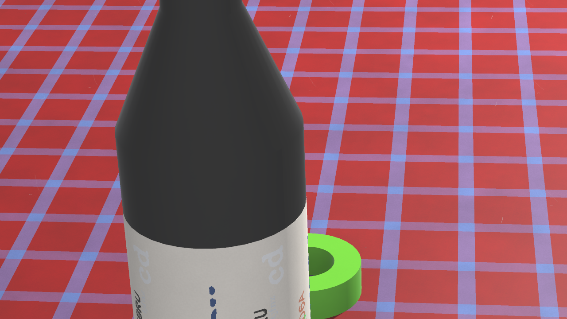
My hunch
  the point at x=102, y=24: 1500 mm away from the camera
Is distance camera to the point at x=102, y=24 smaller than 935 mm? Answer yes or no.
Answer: No.
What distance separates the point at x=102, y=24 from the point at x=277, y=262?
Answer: 642 mm.
